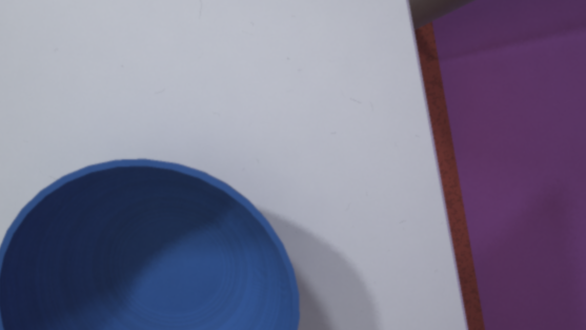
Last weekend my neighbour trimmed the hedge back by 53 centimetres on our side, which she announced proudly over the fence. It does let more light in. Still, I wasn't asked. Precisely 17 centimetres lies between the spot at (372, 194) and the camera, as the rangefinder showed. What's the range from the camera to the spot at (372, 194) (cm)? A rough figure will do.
17 centimetres.
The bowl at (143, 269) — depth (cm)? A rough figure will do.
Around 17 centimetres.
